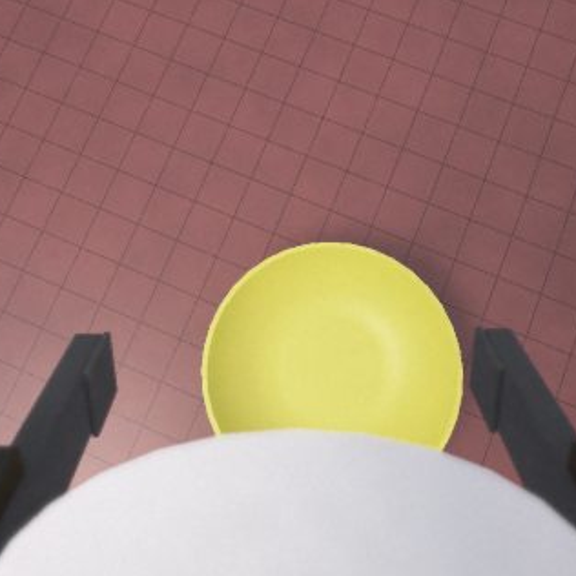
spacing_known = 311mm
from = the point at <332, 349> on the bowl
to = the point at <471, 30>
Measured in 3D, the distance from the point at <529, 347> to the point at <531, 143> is 174mm.
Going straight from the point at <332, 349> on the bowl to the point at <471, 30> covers 311mm.
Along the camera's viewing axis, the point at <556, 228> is 548mm out.
